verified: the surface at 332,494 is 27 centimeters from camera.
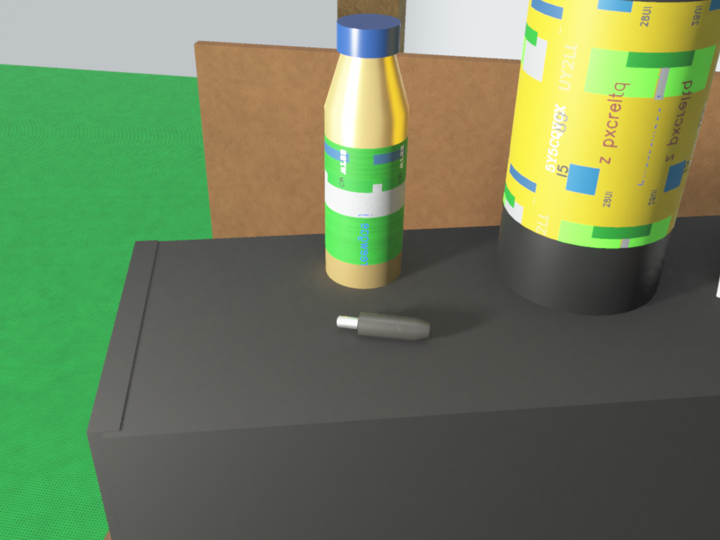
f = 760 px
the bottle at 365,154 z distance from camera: 28.8 centimeters
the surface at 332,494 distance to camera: 27 centimeters
